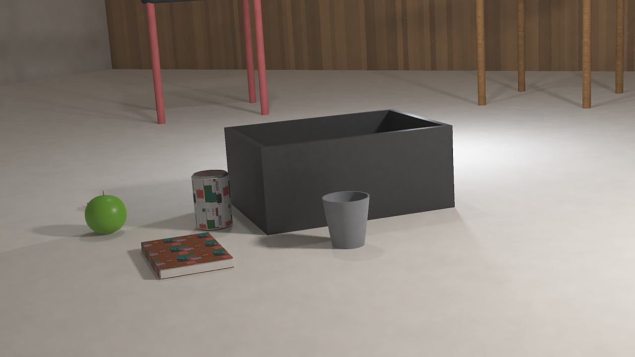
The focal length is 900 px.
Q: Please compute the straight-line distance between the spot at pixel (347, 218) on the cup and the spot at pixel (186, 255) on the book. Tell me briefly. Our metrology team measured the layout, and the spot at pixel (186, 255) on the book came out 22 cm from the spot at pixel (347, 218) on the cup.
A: The stated value is 22 cm.
